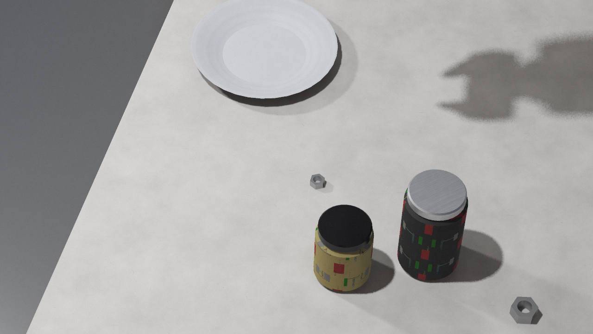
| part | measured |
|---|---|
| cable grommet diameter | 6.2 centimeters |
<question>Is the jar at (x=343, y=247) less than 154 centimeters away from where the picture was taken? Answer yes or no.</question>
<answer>no</answer>
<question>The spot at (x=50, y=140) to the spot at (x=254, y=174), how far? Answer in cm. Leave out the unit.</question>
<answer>94</answer>
